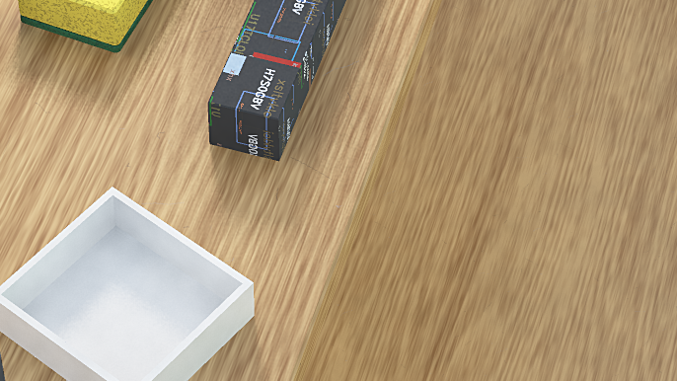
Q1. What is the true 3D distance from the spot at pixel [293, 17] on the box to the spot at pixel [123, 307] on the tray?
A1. 0.22 meters

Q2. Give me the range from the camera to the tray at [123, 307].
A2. 1.28 meters

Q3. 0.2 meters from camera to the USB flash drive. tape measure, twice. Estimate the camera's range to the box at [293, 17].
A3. 1.37 meters

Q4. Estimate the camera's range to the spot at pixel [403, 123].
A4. 2.29 meters

